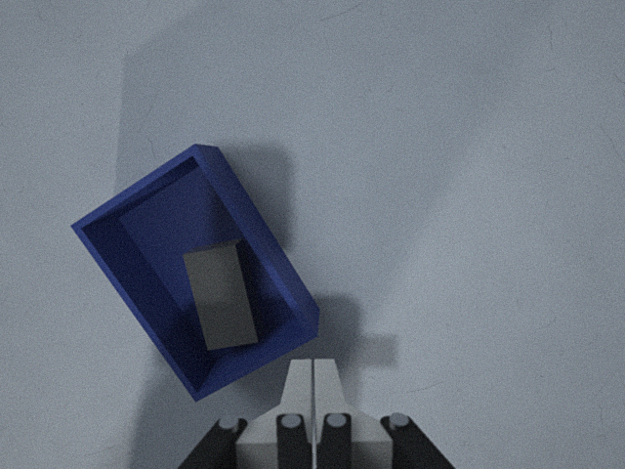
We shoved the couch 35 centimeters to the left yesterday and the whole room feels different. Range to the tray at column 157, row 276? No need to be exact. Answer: 23 centimeters
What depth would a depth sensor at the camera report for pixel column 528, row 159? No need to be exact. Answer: 21 centimeters
